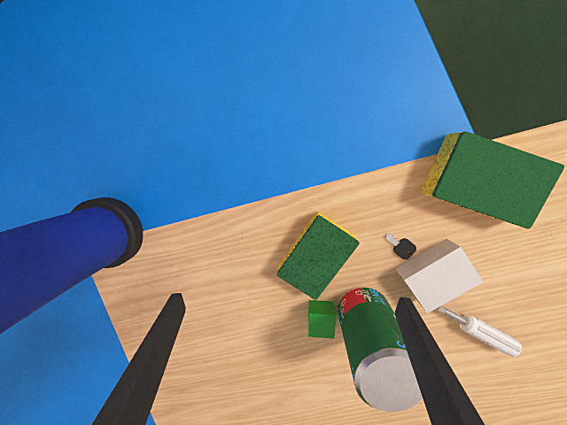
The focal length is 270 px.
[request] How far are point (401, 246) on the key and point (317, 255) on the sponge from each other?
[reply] 11 cm
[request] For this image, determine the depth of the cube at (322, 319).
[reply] 33 cm
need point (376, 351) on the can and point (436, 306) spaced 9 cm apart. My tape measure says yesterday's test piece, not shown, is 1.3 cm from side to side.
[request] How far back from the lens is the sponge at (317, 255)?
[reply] 32 cm
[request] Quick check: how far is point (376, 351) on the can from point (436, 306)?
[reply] 13 cm
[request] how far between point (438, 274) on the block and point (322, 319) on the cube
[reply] 14 cm
